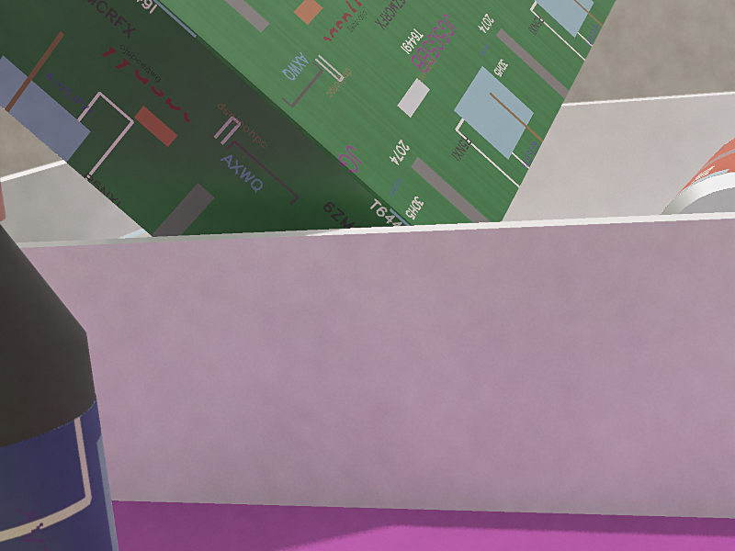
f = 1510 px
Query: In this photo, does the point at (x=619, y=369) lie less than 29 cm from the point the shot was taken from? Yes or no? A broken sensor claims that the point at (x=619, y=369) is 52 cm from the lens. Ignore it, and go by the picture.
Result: no
